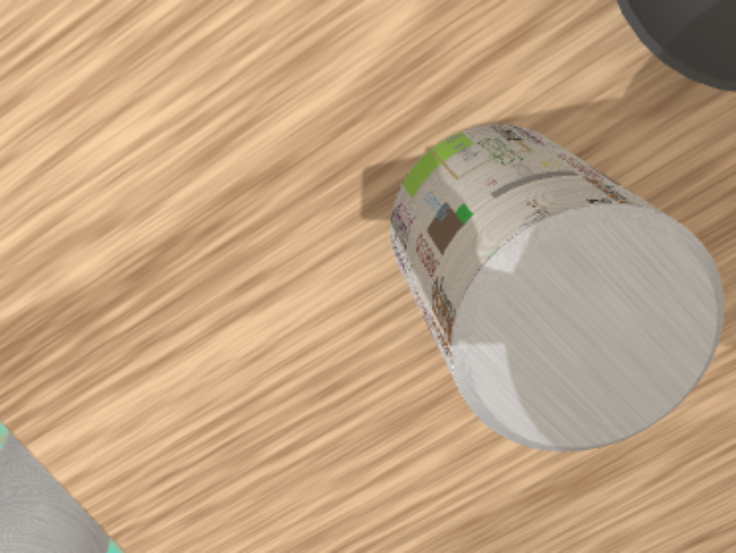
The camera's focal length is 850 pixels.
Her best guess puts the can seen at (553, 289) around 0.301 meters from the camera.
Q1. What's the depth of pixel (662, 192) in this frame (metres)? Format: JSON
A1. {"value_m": 0.345}

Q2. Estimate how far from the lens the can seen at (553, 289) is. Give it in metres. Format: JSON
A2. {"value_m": 0.229}

